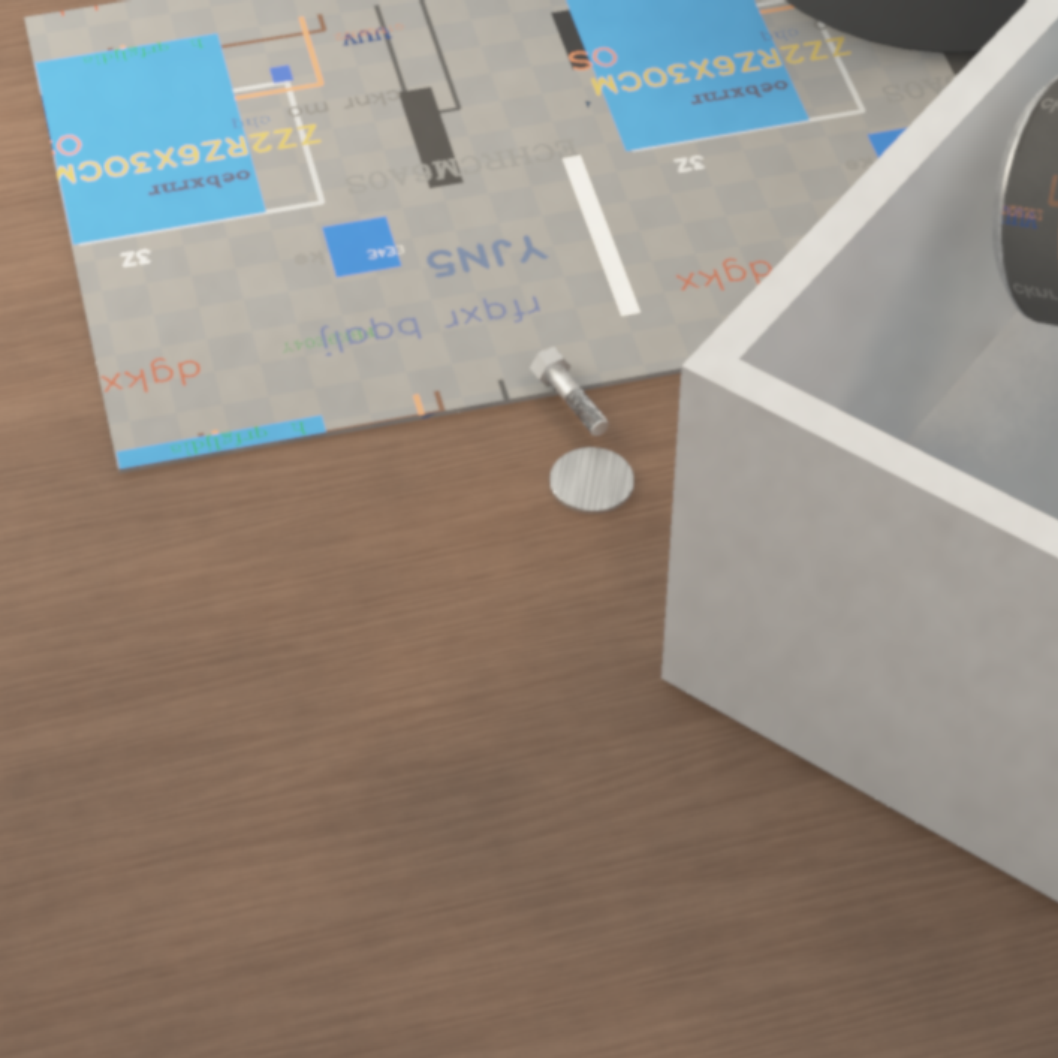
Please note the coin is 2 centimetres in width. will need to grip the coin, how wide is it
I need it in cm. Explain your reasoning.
Real span ≈ 2.0 cm (as stated)
No estimate is needed, so the answer is 2.0 cm.
